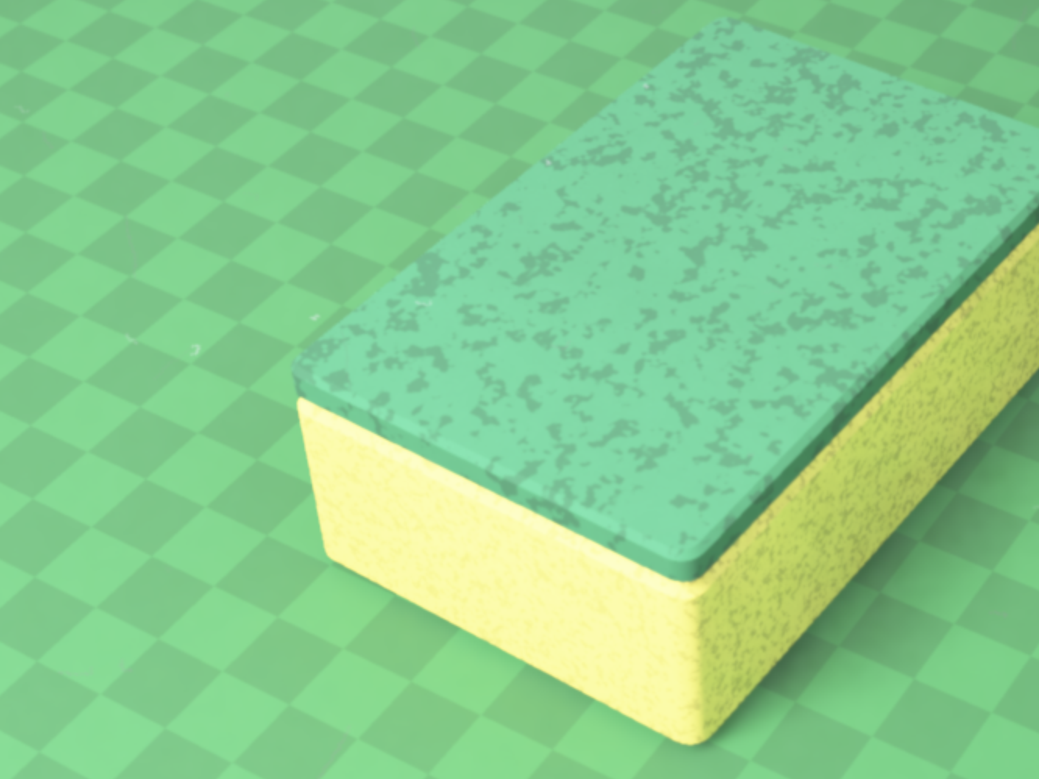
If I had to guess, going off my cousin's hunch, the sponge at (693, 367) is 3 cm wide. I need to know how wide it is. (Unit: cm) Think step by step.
Depth: about 35.3 cm
Edge pixels: (515, 181), (898, 523)
Apparent size = sqrt((898 - 515)^2 + (523 - 181)^2) = 513 px
Focal length: about 2360 px
Actual size = depth * apparent size / focal length = 35.3 * 513 / 2360 = 7.7 cm
